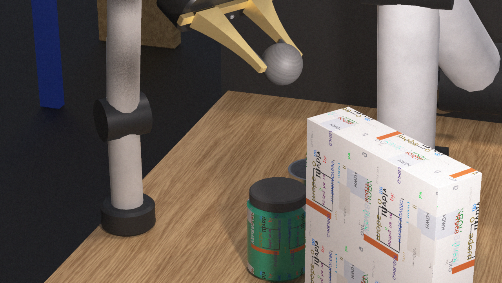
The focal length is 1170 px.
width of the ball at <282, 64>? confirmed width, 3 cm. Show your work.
Physical span ≈ 3.0 cm, as given
No estimate is needed, so the answer is 3.0 cm.
